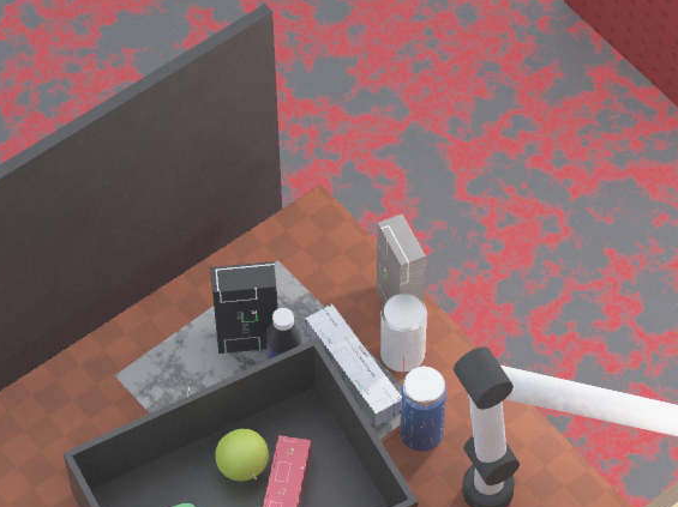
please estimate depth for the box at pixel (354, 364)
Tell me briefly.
The depth of the box at pixel (354, 364) is 3.39 m.
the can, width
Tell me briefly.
For the can, the width is 0.06 m.
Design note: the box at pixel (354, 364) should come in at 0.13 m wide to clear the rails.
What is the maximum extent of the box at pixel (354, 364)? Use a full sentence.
The overall length of the box at pixel (354, 364) works out to 0.2 m.
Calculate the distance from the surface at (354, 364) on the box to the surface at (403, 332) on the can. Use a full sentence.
A string stretched from the surface at (354, 364) on the box to the surface at (403, 332) on the can would measure 0.1 m.
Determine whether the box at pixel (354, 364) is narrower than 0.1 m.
Yes.
